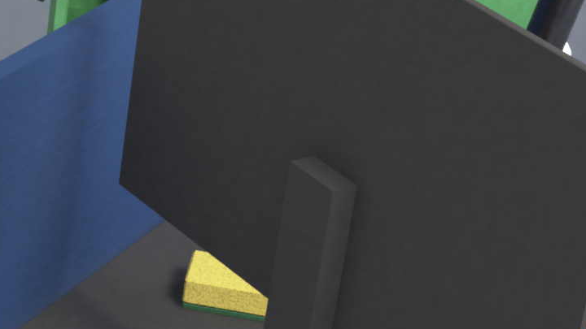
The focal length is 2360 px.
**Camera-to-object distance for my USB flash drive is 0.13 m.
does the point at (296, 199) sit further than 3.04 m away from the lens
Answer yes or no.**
no

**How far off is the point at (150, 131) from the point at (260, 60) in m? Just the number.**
0.18

